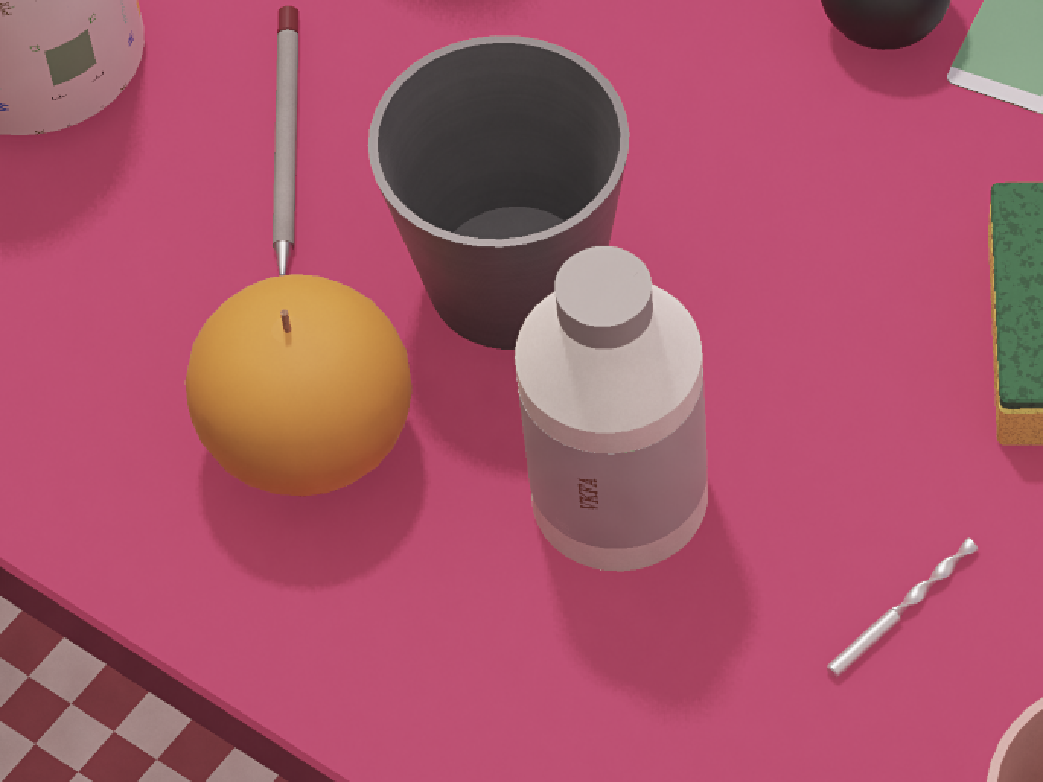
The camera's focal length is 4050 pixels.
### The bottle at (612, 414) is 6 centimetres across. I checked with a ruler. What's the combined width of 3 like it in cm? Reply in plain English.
Going by the figure you gave, it's 18 centimetres.

